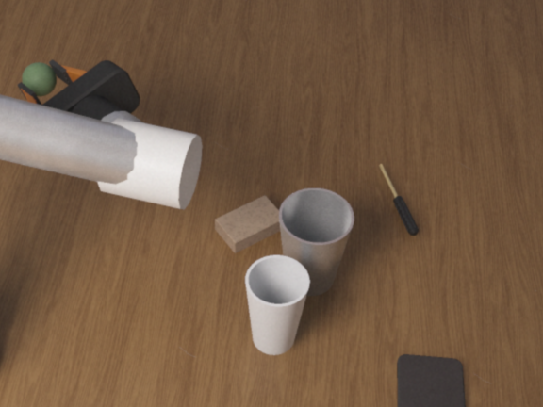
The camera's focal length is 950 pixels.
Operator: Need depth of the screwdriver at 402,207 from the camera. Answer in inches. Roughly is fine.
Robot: ~48 inches
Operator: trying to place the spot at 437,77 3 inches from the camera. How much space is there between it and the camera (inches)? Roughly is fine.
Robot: ~56 inches
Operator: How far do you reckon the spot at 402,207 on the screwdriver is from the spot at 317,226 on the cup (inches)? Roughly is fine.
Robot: ~6 inches
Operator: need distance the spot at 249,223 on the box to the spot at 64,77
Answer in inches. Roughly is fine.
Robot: ~11 inches
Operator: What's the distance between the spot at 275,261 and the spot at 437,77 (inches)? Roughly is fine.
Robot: ~20 inches
